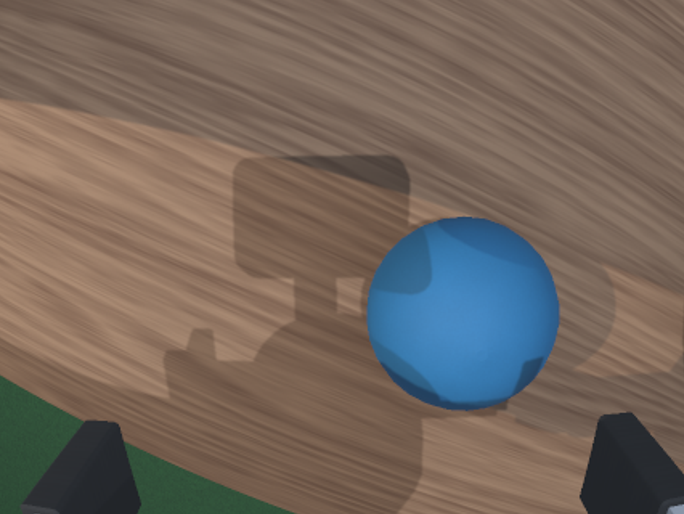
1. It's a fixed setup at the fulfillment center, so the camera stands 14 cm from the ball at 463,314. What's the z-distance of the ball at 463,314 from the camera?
14 cm.
